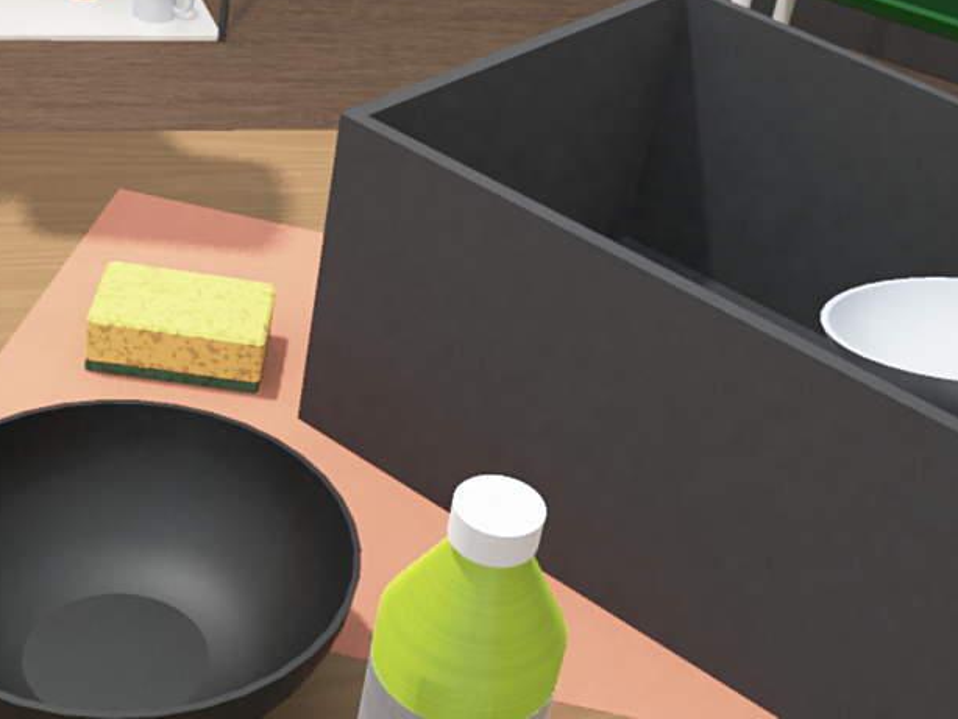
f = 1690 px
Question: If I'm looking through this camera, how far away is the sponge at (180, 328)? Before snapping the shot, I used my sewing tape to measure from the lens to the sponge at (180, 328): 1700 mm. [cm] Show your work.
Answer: Distance ≈ 170.0 cm, as given
There's nothing to calculate: the depth is 170.0 cm.
